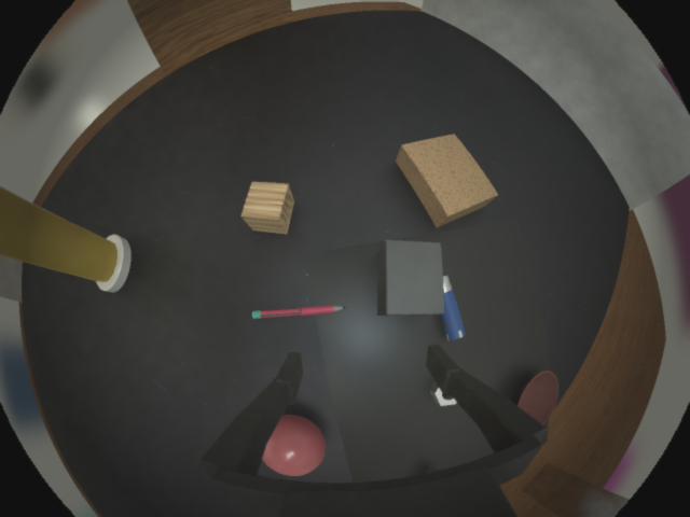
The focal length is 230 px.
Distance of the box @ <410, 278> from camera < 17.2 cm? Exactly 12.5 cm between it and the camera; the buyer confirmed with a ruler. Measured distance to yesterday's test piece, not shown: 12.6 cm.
Yes.
